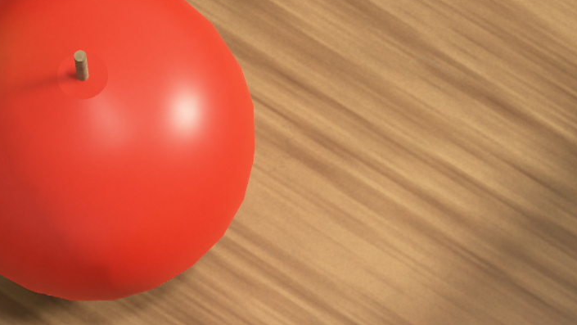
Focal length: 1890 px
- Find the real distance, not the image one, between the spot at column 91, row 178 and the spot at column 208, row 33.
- 1.8 inches
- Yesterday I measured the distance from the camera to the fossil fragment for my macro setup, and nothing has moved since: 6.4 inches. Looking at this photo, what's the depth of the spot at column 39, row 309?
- 17.6 inches
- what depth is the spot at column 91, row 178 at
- 15.4 inches
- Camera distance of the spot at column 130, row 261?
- 15.9 inches
